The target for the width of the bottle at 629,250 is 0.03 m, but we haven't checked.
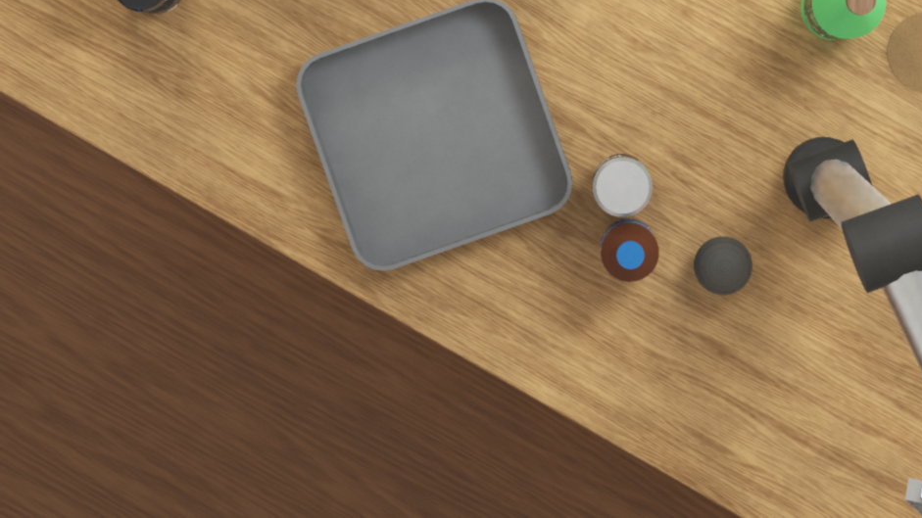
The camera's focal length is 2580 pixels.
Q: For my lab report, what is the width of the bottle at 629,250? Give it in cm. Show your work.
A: Depth ≈ 284.8 cm
Opposite edges: (601, 250), (657, 250)
Span in pixels = 657 − 601 = 56 px
True span = depth × span in pixels / focal length = 284.8 × 56 / 2580 = 6.2 cm
